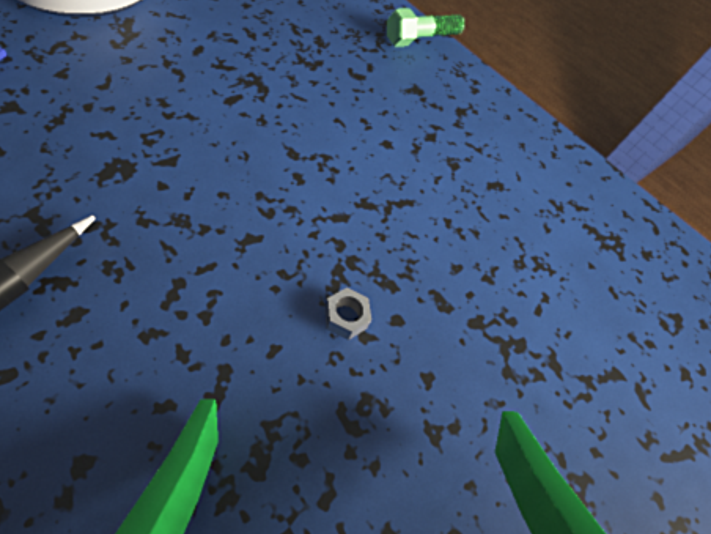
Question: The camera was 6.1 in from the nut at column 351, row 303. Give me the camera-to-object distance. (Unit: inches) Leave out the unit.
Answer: 6.1

